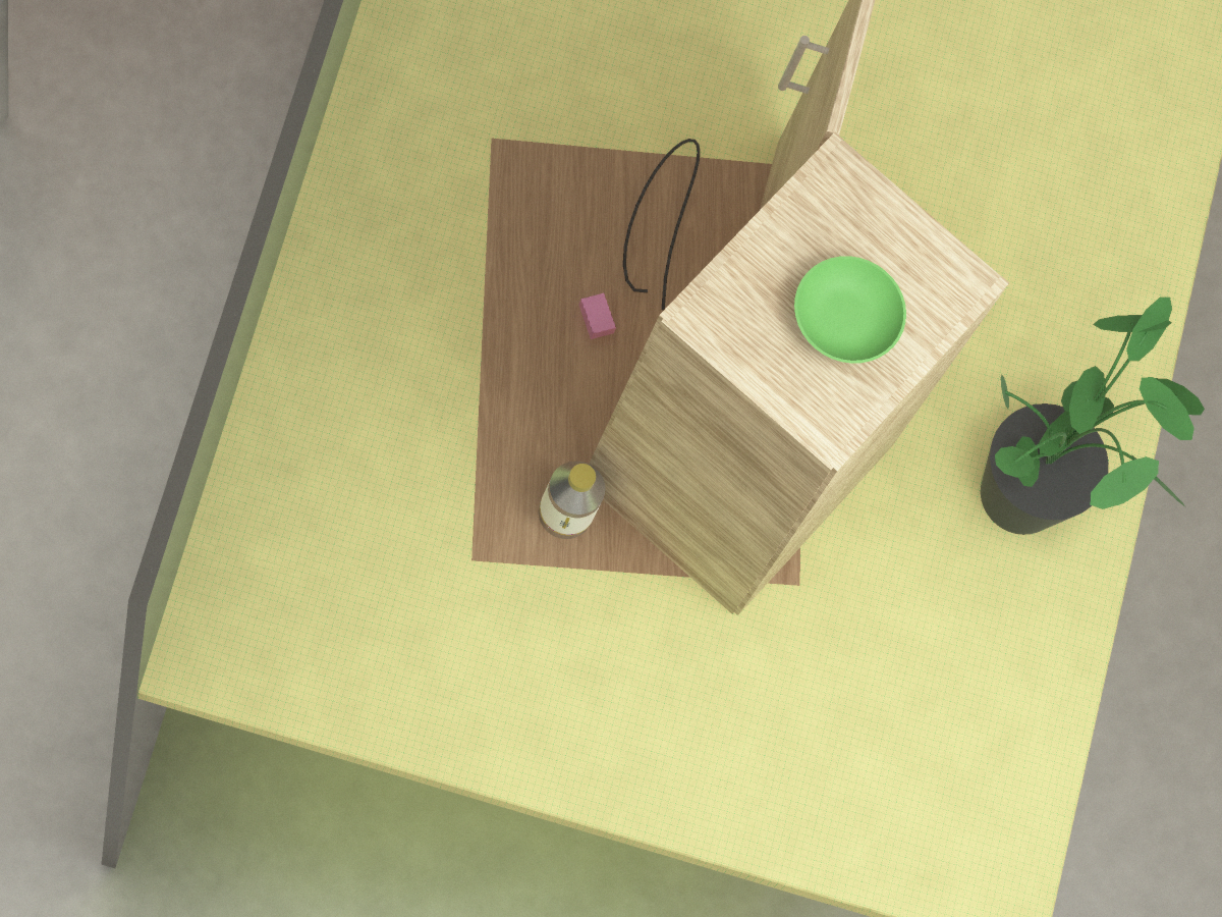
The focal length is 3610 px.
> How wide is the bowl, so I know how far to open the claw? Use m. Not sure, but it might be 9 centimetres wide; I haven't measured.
0.12 meters.
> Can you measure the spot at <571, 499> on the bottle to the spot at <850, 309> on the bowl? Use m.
0.5 meters.
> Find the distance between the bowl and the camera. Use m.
3.76 meters.
